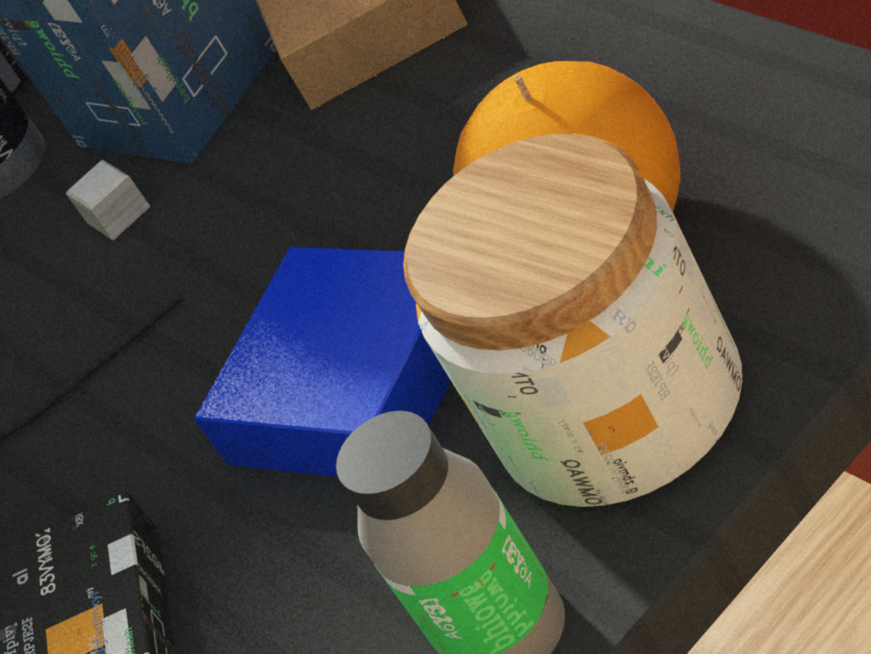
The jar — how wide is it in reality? ~8.4 cm.
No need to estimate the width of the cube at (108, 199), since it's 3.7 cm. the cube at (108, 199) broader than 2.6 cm Yes.
